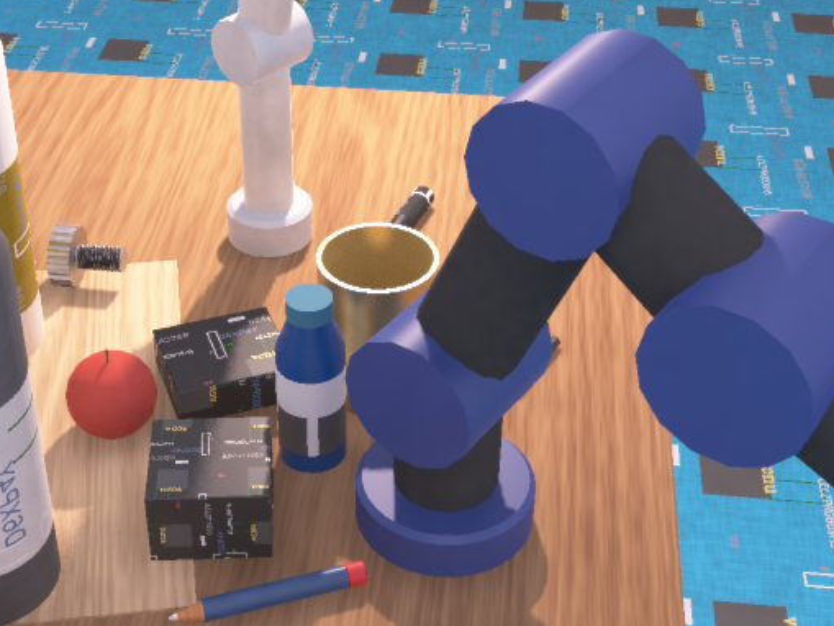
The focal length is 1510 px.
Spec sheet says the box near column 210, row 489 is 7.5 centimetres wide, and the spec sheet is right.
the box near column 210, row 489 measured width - 7.5 centimetres
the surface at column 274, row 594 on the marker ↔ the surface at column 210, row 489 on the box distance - 7.2 centimetres
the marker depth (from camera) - 88.5 centimetres
